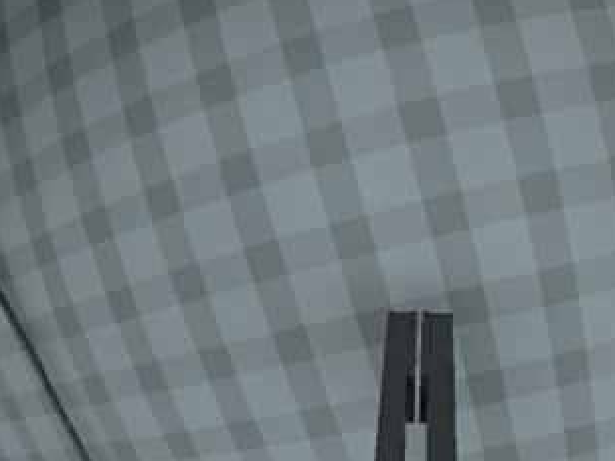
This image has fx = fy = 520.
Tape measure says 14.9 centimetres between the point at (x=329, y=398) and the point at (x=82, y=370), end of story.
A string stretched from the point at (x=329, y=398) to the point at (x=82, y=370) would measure 14.9 centimetres.
